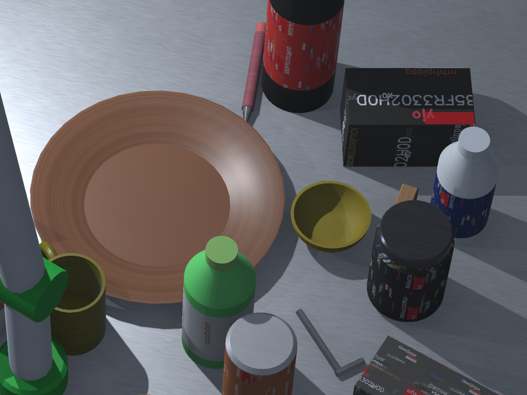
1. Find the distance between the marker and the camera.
Approx. 247 cm.
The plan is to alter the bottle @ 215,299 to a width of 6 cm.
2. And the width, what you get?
Approx. 7 cm.
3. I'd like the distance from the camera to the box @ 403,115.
Approx. 236 cm.
